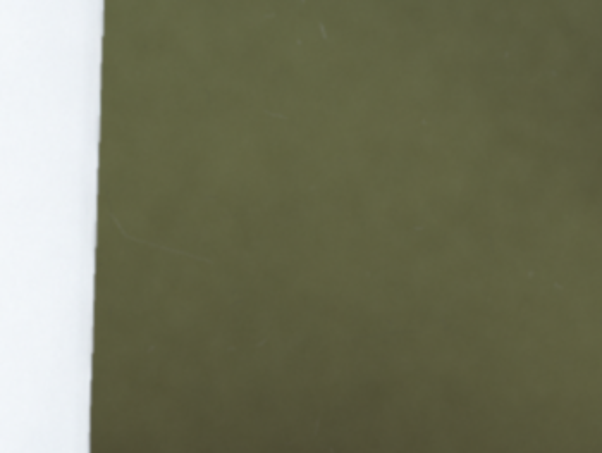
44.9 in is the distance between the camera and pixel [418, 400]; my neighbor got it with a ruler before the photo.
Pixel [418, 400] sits 44.9 in from the camera.
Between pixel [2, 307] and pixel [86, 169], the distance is 1.2 in.
